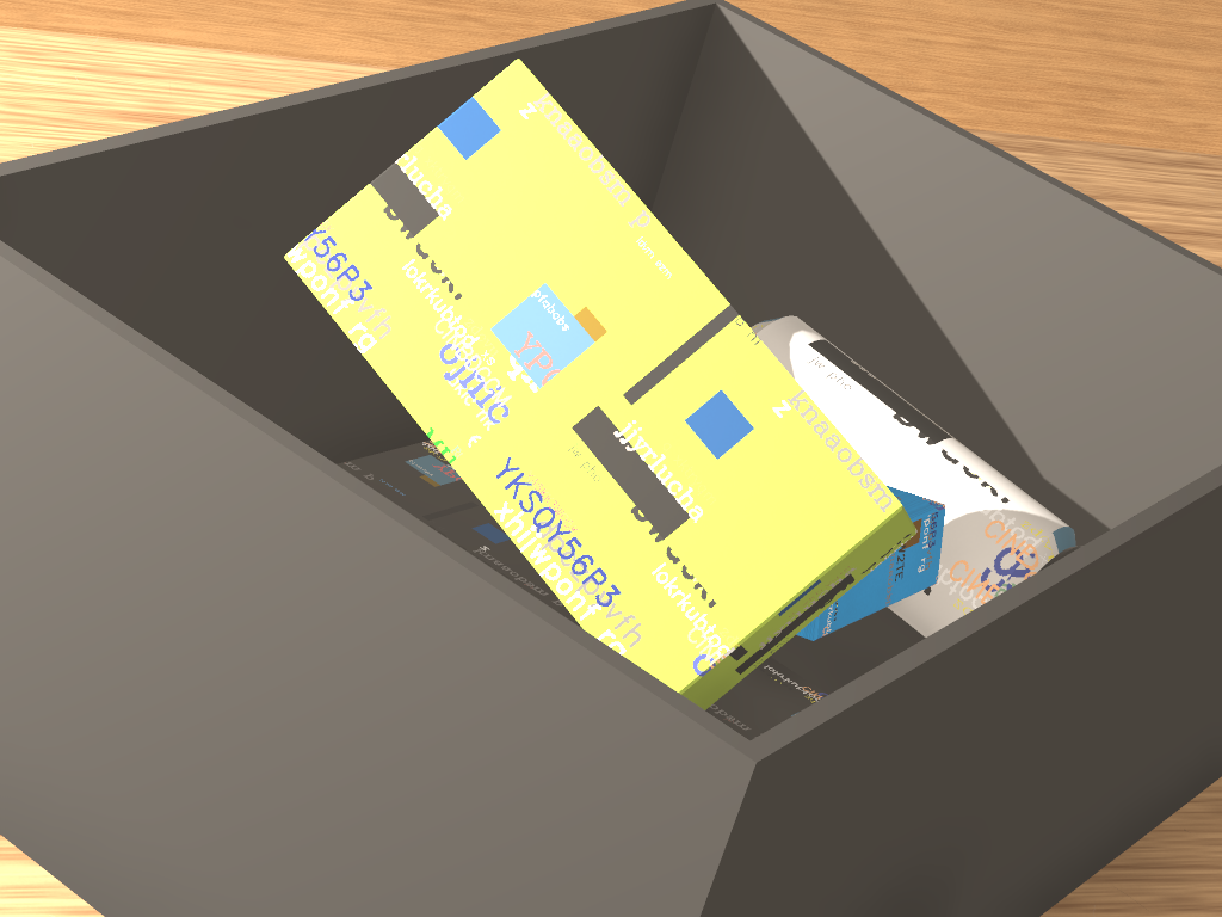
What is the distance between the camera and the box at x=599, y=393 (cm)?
88.3 cm
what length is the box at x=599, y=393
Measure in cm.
18.5 cm
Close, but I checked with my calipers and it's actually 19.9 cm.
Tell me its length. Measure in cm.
19.9 cm
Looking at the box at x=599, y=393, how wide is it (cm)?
9.9 cm
